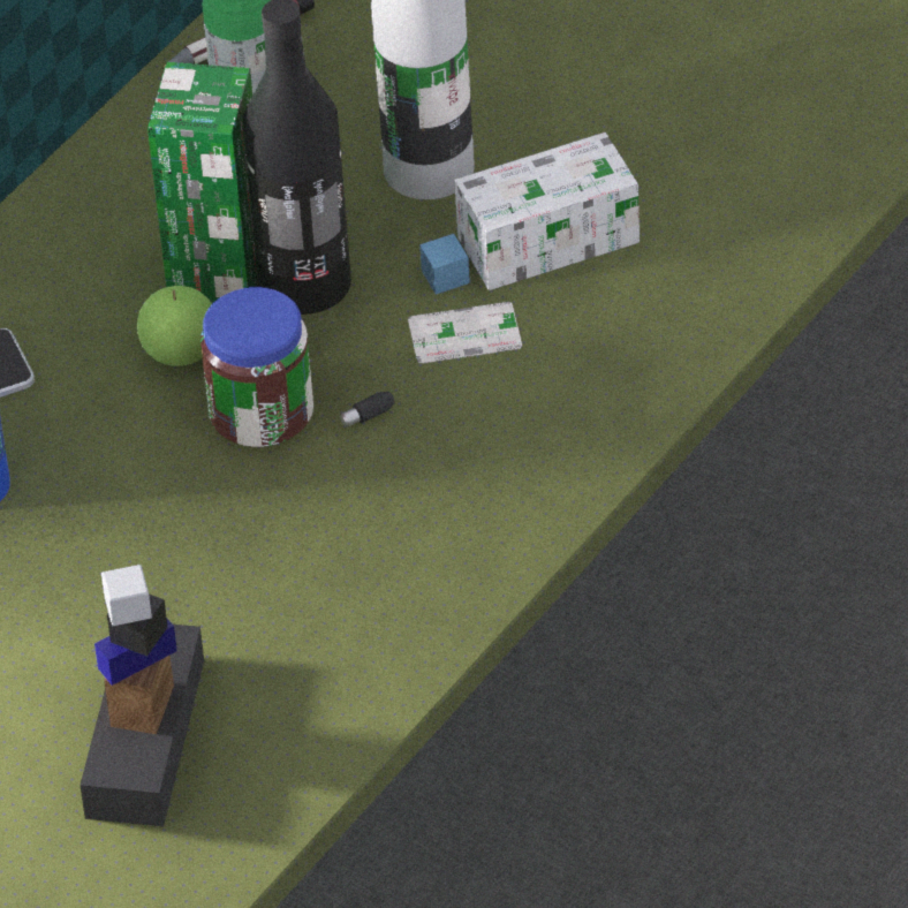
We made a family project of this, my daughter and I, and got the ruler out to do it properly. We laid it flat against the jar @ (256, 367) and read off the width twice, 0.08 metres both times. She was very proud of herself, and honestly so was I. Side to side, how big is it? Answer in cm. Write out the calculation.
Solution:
Physical size ~ 8.0 cm (from the question)
No estimate is needed, so the answer is 8.0 cm.
